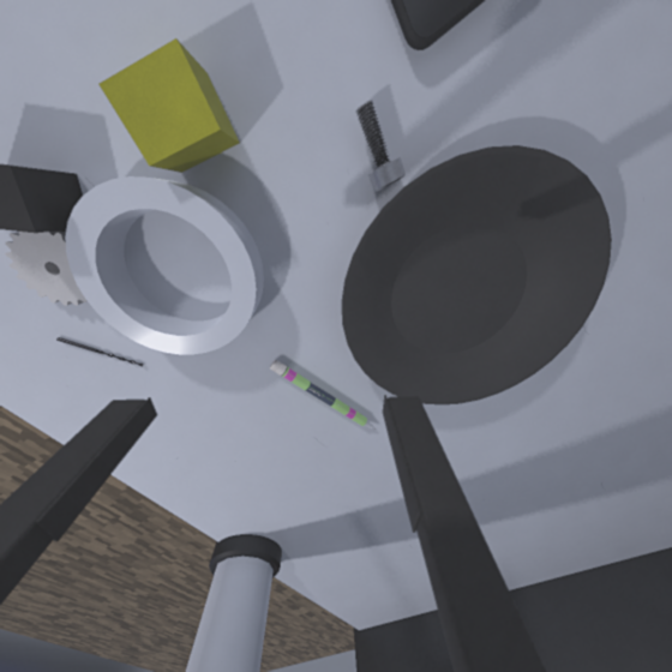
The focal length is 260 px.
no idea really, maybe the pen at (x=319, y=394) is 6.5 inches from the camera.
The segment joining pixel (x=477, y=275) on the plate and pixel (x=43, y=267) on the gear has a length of 11.2 inches.
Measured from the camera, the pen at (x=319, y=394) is 8.6 inches away.
